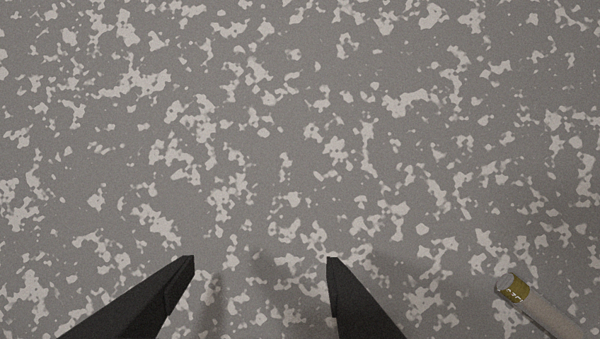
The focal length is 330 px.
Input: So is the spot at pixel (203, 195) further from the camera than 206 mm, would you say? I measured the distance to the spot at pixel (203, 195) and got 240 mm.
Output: yes
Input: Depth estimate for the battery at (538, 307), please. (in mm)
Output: 210
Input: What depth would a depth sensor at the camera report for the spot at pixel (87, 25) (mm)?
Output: 253
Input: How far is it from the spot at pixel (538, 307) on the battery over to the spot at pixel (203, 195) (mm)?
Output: 237
